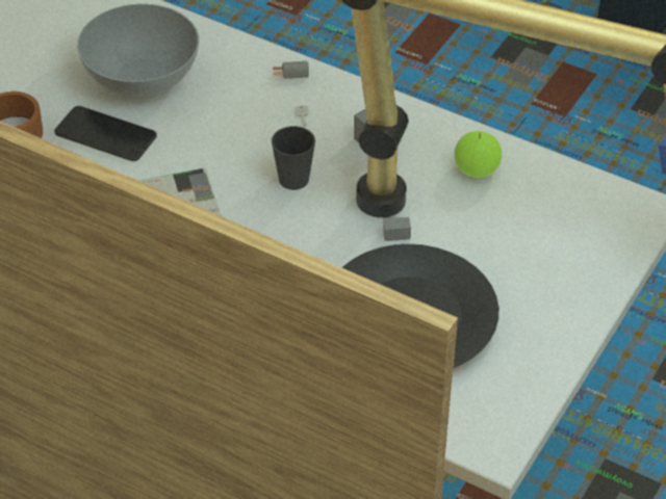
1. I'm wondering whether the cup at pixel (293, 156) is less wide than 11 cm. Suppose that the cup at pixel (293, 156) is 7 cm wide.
Yes.
